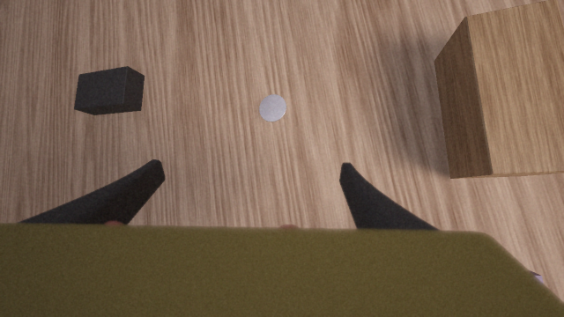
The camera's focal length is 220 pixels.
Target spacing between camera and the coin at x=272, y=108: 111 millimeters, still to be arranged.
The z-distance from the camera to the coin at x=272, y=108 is 200 millimeters.
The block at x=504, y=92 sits 116 millimeters from the camera.
